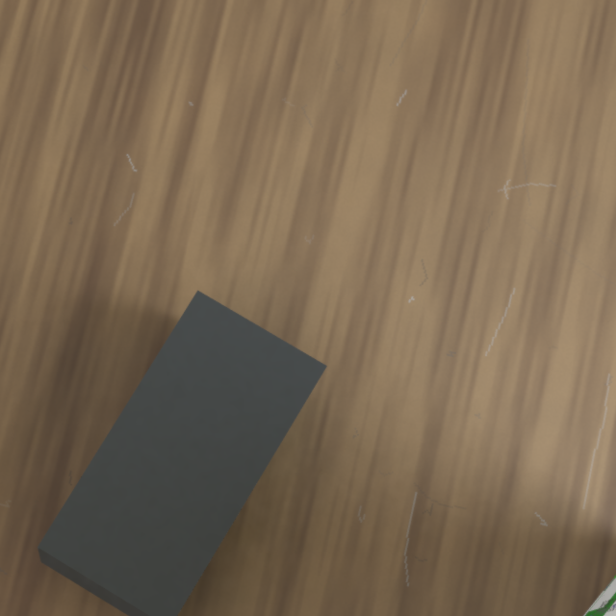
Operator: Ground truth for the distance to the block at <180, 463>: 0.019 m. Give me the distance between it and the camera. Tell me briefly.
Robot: I think there's been a mix-up: it looks like 0.512 m, not 0.019 m.
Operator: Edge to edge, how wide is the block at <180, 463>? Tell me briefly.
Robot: It's about 0.048 m across.
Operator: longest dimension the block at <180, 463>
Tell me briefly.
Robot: My estimate is 0.101 m.
